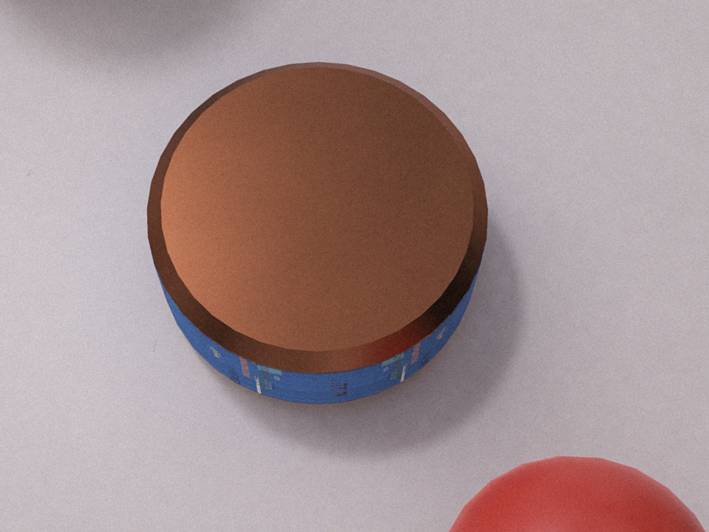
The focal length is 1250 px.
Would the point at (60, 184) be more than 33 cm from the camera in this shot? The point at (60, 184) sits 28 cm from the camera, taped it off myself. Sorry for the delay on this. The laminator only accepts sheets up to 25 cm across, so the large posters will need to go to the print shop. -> Nope.
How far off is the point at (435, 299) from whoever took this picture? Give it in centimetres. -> 24
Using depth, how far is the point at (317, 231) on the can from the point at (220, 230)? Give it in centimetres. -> 2
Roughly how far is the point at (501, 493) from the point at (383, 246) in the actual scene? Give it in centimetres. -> 5
